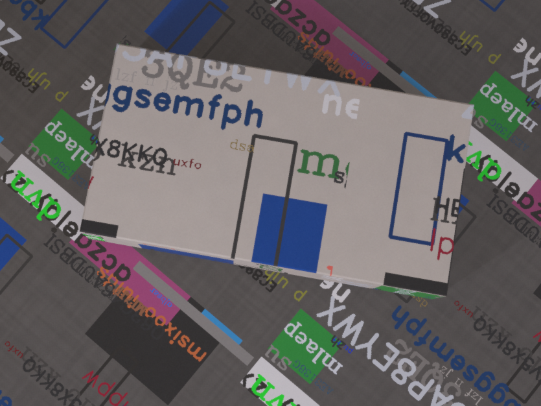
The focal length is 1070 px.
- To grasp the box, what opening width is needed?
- It's about 9.3 cm across.
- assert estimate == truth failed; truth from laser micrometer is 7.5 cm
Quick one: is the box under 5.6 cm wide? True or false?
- False.
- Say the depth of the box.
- The camera is 40.1 cm from the box.
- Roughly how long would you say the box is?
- It's 13.8 cm long.
